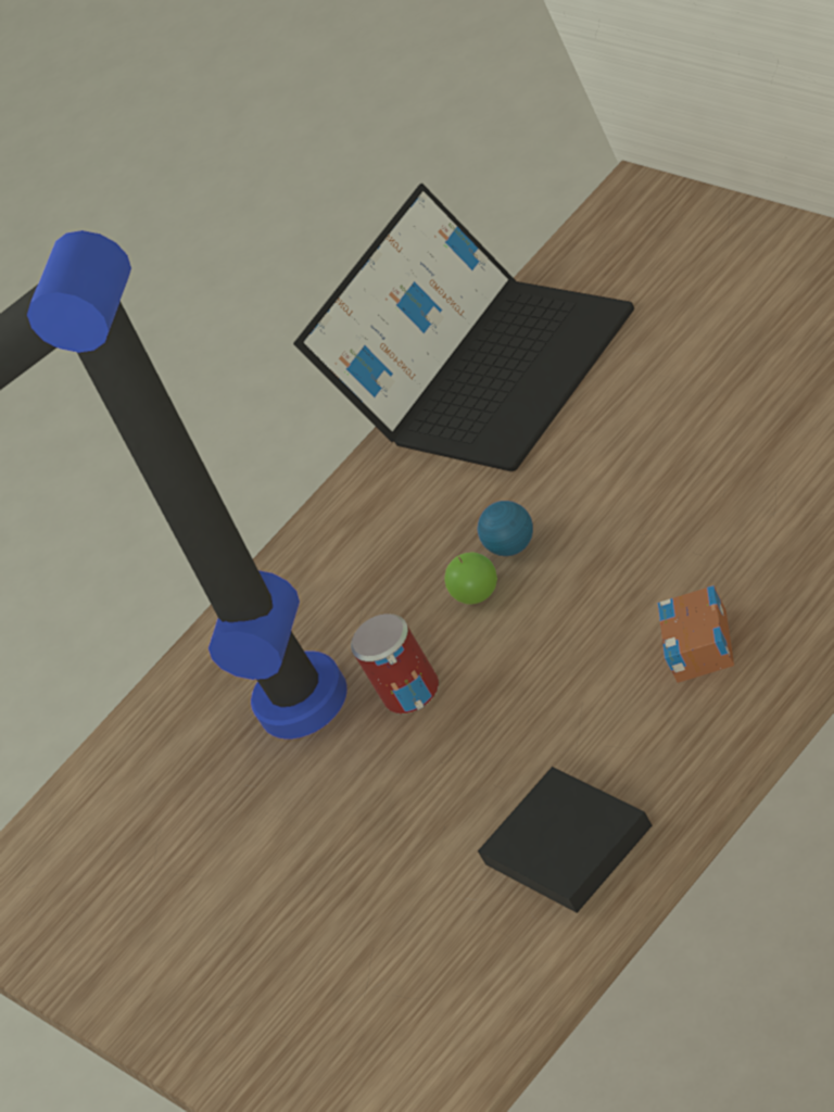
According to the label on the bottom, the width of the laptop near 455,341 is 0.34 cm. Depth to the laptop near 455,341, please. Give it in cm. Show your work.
0.34 cm can't be right, so I'll go by the picture.
True size: about 34.5 cm
Endpoints: (358, 260), (560, 408)
Size in pixels = sqrt((560 - 358)^2 + (408 - 260)^2) = 250 px
Focal length: about 3210 px
Depth = focal length * true size / size in pixels = 3210 * 34.5 / 250 = 443.0 cm
